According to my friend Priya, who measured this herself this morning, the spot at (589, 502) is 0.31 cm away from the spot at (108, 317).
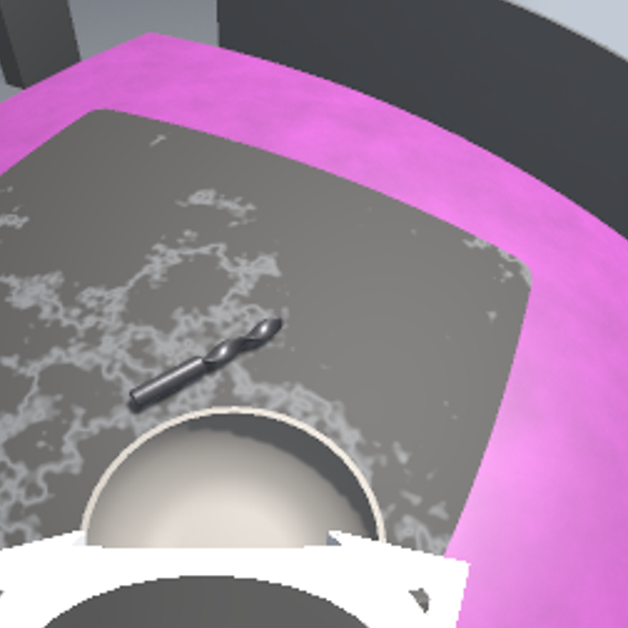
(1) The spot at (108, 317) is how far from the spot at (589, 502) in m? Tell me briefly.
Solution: That 0.31 cm doesn't fit this picture. I'd estimate 0.306 m.
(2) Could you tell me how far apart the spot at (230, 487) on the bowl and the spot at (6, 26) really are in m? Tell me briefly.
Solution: Roughly 2.526 m.
